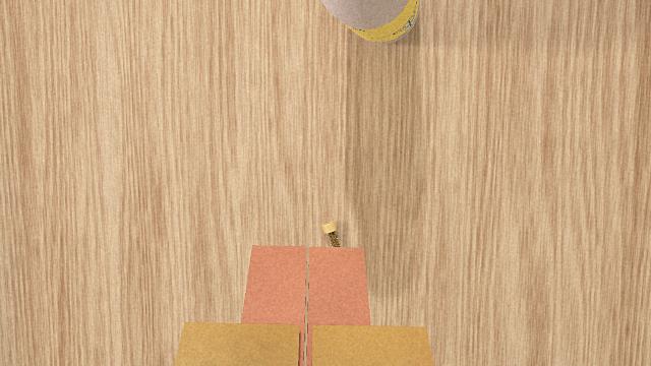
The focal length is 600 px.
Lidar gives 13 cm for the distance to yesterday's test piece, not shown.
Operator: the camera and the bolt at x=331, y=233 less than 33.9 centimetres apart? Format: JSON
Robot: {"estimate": false}
